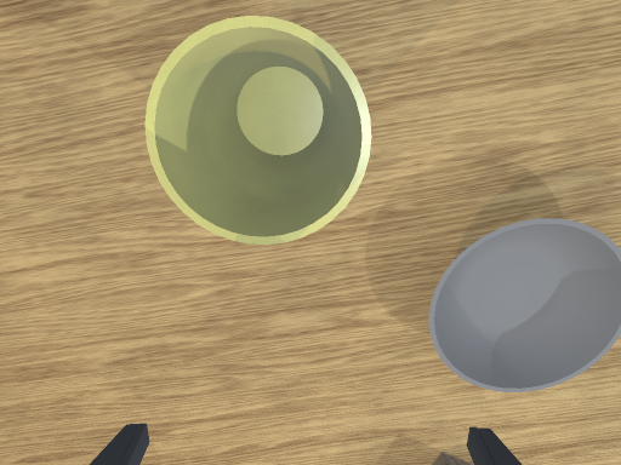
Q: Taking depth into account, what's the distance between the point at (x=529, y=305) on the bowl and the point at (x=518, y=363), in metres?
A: Roughly 0.036 metres
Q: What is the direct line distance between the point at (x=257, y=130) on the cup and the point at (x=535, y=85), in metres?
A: Roughly 0.144 metres
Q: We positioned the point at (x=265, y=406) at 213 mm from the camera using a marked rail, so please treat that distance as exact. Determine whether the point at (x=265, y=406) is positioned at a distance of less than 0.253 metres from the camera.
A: Yep
